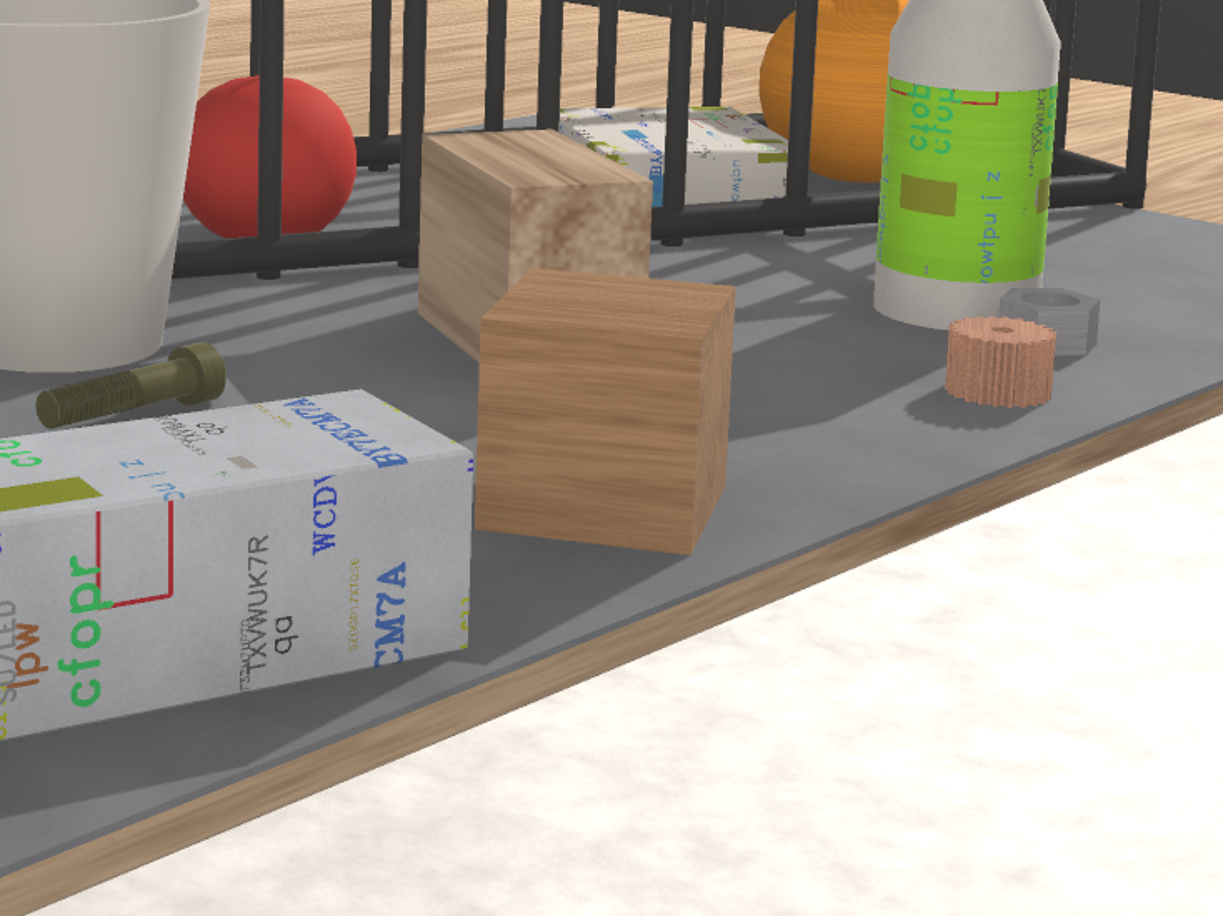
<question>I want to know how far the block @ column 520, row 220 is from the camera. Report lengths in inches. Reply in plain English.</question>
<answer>It's about 26.5 inches away.</answer>
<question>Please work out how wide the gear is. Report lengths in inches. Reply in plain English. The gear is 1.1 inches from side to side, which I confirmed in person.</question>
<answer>1.1 inches, as you mentioned.</answer>
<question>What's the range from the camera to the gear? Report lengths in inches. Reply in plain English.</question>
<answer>The camera is 26.3 inches from the gear.</answer>
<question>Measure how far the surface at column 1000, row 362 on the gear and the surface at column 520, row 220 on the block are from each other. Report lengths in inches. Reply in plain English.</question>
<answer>I get 5.2 inches.</answer>
